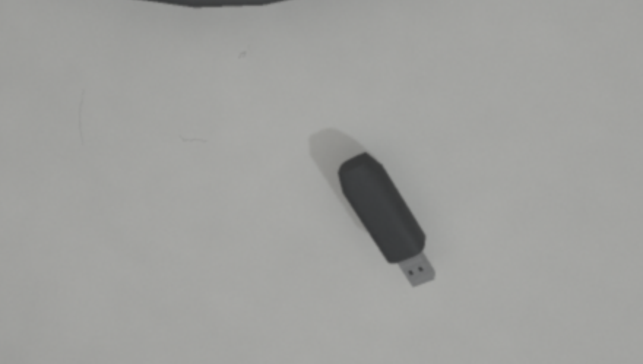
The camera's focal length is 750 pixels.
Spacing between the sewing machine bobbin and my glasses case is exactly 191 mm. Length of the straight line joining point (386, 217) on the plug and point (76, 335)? roughly 147 mm
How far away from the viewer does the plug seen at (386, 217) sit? roughly 231 mm
